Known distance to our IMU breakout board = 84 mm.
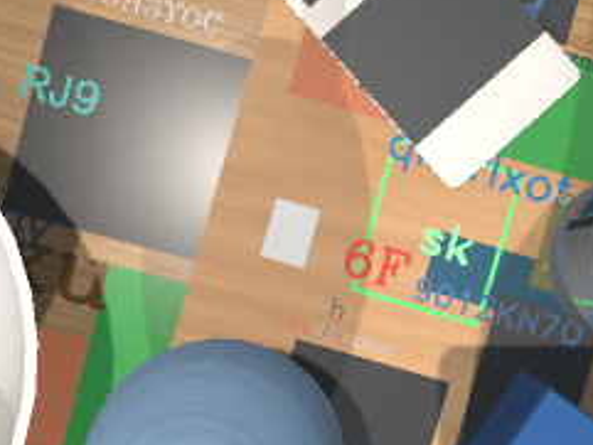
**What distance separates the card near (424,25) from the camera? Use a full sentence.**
The card near (424,25) sits 223 mm from the camera.

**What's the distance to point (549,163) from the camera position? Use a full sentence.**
The distance between the lens and point (549,163) is 218 mm.

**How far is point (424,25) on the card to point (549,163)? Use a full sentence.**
The Euclidean distance from point (424,25) on the card to point (549,163) measures 57 mm.

